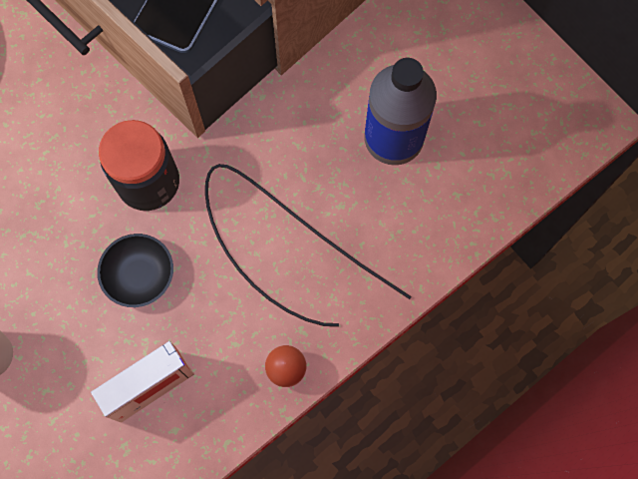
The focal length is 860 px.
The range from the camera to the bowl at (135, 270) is 93.4 centimetres.
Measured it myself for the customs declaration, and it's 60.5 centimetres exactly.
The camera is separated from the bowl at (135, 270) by 60.5 centimetres.
